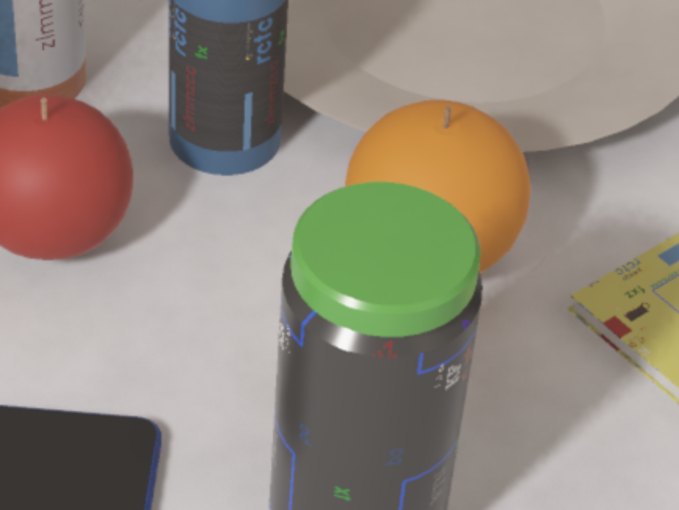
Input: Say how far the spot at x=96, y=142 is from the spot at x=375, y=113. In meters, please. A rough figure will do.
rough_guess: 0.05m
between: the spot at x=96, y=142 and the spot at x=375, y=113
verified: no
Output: 0.16m
